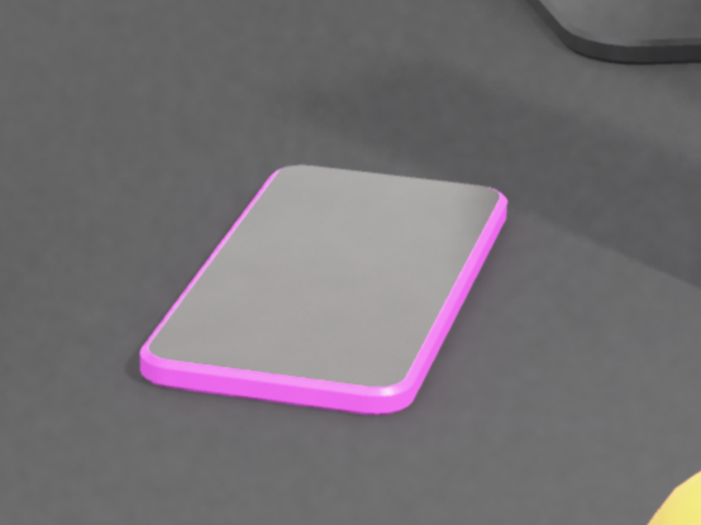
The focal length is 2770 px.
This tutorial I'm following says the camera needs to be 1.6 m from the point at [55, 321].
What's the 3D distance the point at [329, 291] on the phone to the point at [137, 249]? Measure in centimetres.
7.6 cm
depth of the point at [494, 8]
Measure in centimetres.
108.8 cm
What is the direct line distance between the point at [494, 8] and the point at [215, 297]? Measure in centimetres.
32.2 cm
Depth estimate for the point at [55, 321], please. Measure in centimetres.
80.2 cm
